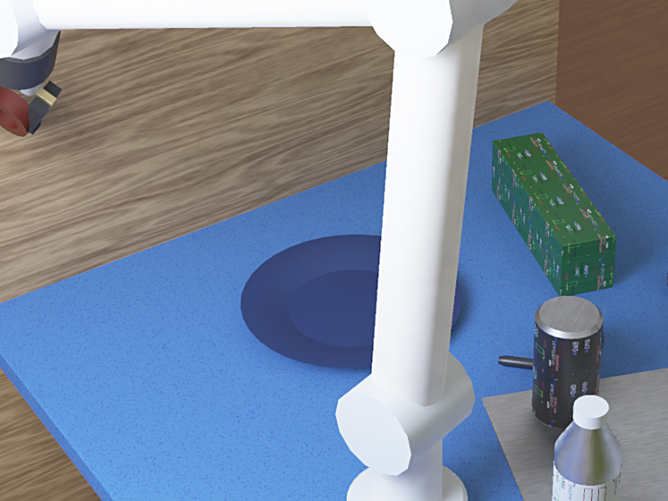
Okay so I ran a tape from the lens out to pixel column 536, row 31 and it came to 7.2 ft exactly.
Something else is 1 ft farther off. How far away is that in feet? 8.2
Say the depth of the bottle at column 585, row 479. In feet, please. 5
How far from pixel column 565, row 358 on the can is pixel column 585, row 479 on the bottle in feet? 0.6
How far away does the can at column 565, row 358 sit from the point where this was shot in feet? 5.5
